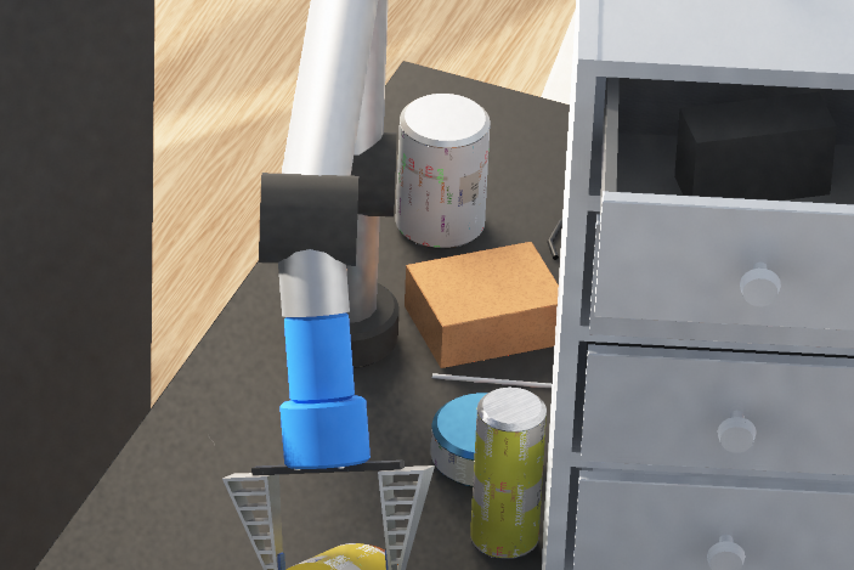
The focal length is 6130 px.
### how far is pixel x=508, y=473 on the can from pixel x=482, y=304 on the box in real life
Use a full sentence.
The distance from pixel x=482, y=304 on the box to pixel x=508, y=473 on the can is 28 centimeters.

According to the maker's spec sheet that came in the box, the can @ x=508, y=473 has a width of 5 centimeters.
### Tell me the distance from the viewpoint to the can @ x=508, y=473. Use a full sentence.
The camera depth at the can @ x=508, y=473 is 450 centimeters.

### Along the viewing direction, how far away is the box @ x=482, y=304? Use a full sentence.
The distance between the lens and the box @ x=482, y=304 is 473 centimeters.

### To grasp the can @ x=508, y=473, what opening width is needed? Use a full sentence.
In reality, the can @ x=508, y=473 is 5 centimeters wide.

